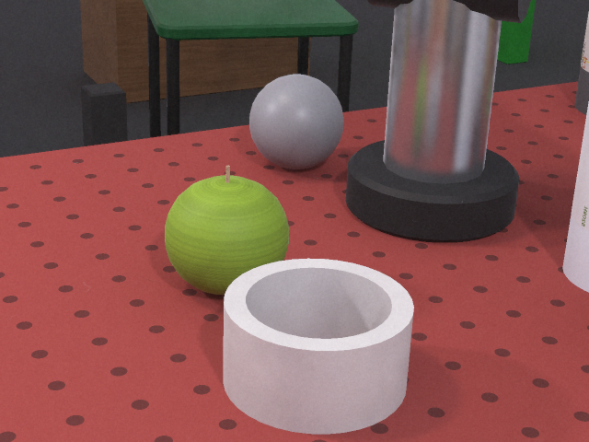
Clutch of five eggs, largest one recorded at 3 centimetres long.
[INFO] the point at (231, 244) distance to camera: 61.4 centimetres.
